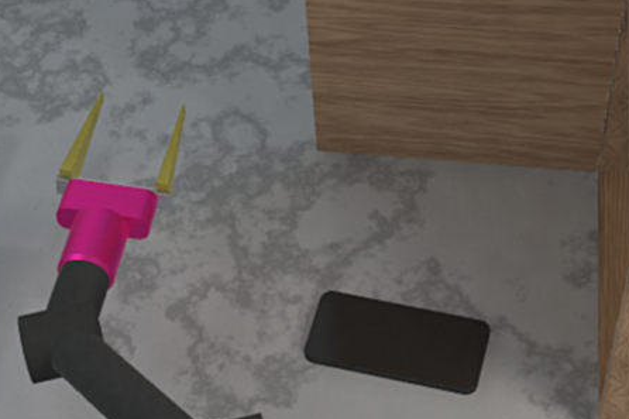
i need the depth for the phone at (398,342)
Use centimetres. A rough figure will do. approximately 137 centimeters
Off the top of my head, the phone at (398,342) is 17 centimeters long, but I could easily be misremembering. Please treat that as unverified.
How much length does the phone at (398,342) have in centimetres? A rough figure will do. approximately 16 centimeters
